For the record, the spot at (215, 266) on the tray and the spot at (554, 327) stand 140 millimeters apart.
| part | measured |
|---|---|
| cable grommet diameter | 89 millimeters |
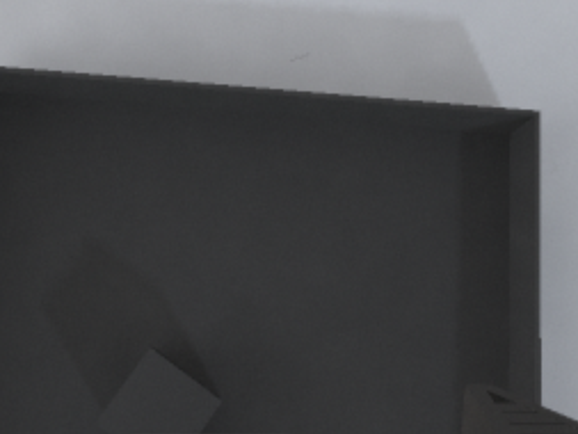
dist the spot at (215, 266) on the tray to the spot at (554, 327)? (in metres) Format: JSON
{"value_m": 0.14}
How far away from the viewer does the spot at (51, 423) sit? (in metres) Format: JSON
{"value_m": 0.359}
